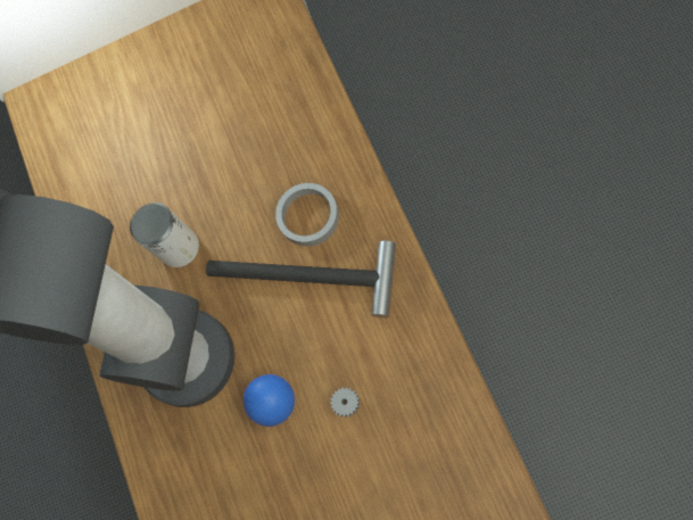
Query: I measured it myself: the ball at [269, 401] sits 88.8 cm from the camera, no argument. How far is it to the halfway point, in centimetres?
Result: That would be 44.4 cm.
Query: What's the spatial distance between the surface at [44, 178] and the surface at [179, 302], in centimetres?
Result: Straight line: 32.9 cm.
